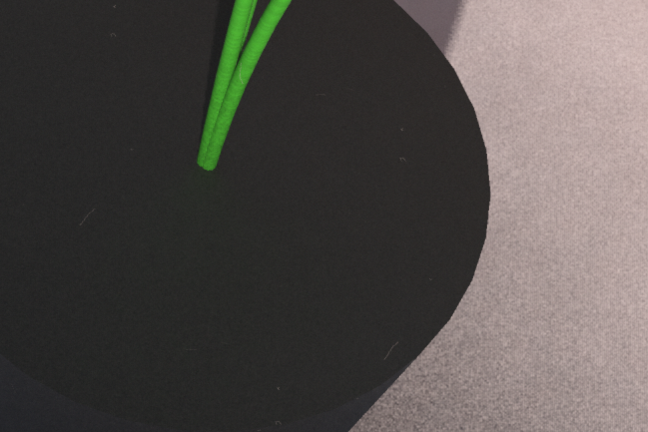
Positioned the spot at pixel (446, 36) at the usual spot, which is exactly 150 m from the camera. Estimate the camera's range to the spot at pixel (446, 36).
150 m can't be right. It looks like about 0.742 m.
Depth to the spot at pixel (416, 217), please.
0.555 m.
